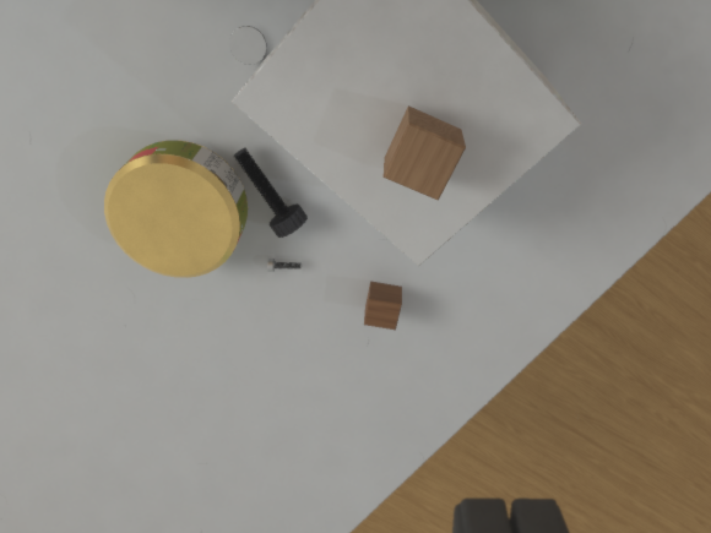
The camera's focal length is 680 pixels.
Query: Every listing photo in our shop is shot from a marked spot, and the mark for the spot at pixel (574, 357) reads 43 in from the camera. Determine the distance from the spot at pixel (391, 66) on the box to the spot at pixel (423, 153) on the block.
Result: 1.4 in
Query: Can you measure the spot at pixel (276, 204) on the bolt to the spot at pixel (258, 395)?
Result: 5.2 in
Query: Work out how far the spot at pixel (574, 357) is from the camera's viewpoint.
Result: 43 in
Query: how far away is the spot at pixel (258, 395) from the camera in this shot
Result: 16.1 in
